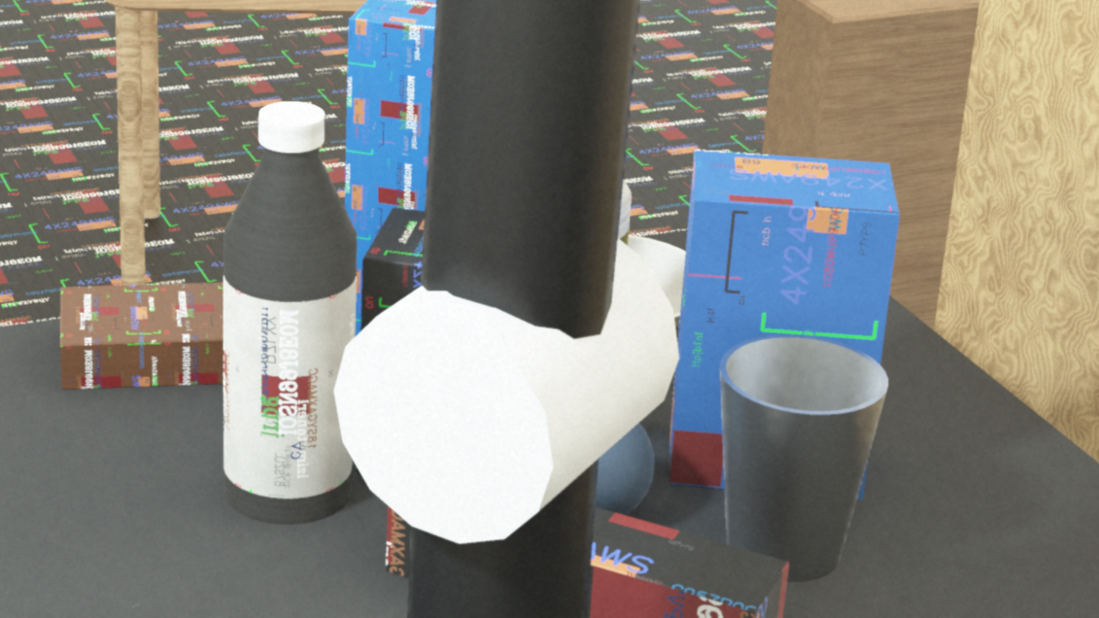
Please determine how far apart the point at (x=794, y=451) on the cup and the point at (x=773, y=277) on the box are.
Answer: ~10 cm.
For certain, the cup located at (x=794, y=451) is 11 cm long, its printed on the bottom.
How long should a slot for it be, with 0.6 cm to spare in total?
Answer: 11.6 cm.
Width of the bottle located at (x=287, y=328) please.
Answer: ~6.4 cm.
